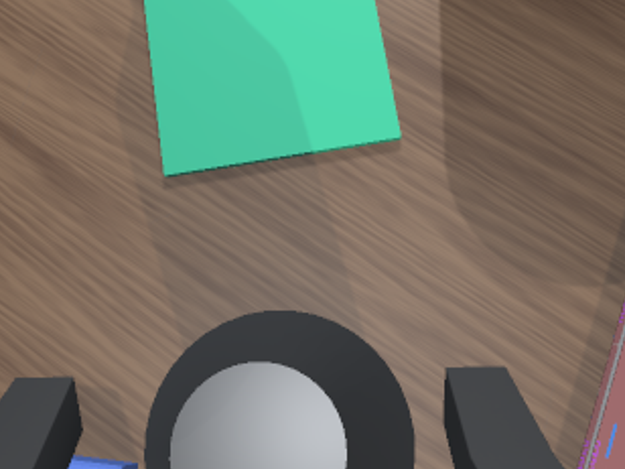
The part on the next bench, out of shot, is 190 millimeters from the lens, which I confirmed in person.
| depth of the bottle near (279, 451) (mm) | 138 |
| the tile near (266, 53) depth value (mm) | 308 |
